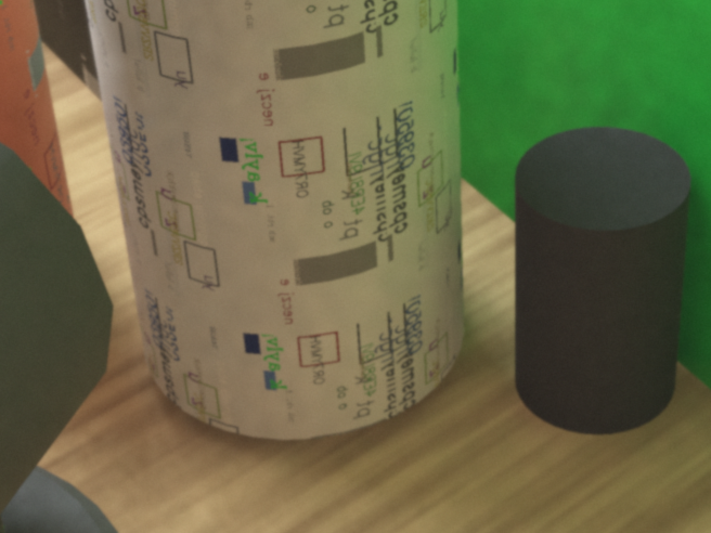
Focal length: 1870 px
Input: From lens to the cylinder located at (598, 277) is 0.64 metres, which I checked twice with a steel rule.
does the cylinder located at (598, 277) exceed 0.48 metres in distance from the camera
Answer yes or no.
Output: Yes.
